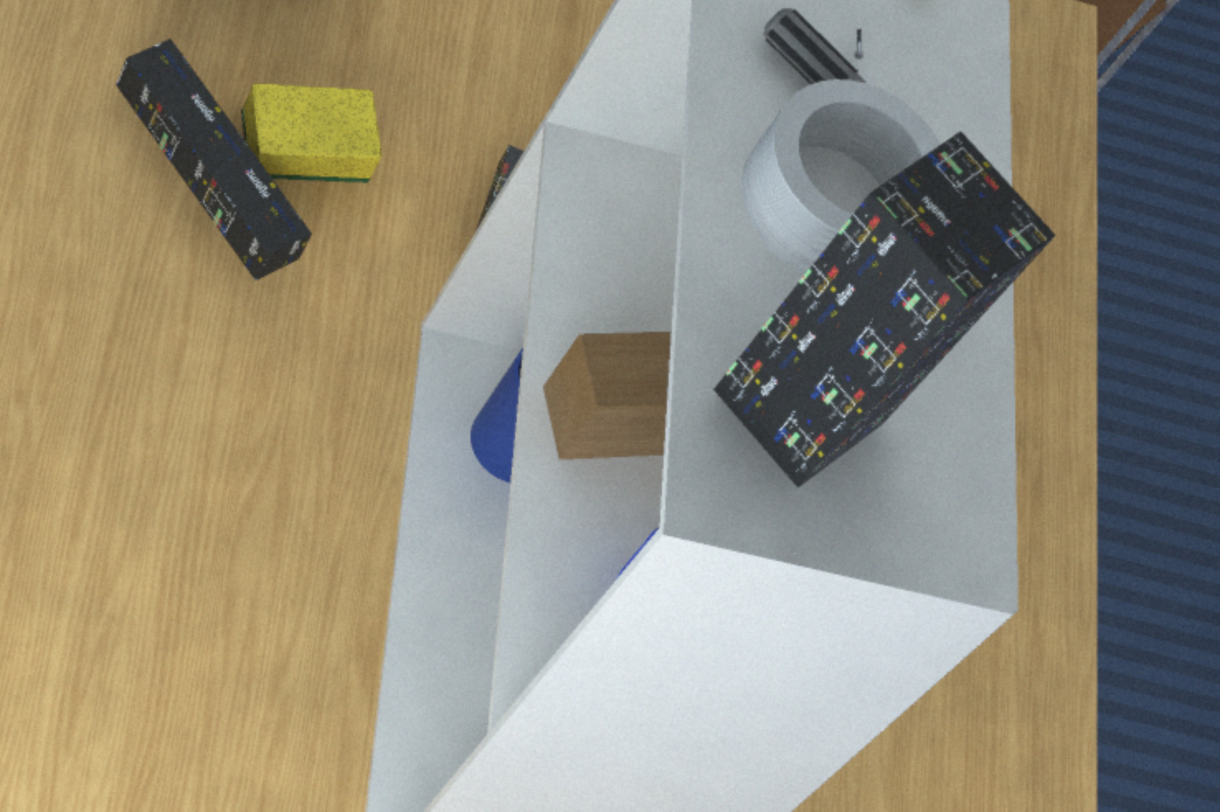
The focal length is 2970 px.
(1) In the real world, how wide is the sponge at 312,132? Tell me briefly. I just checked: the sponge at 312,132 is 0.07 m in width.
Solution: Measured across, the sponge at 312,132 comes to 0.07 m.
